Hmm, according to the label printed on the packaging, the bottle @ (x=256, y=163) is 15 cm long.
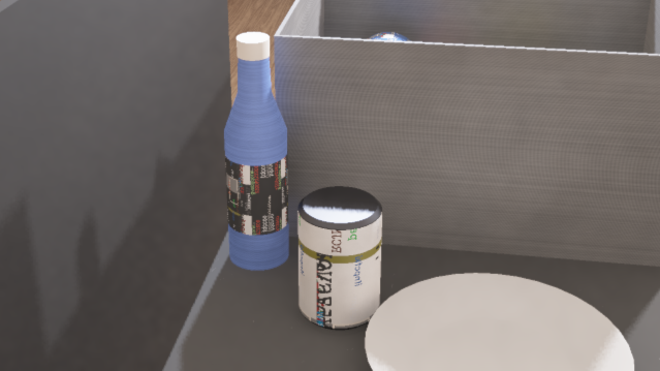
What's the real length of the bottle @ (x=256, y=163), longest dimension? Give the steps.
Real size = 15.0 cm (given)
Answer: 15.0 cm
